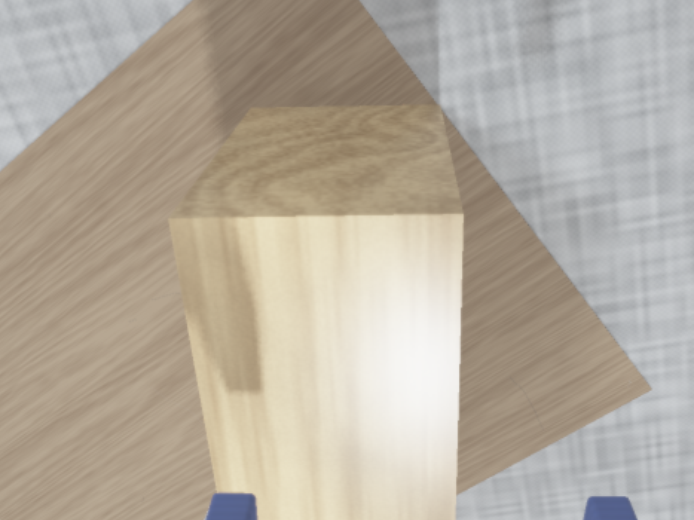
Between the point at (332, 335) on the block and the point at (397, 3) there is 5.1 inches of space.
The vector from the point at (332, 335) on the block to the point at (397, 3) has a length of 5.1 inches.
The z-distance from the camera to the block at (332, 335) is 7.3 inches.
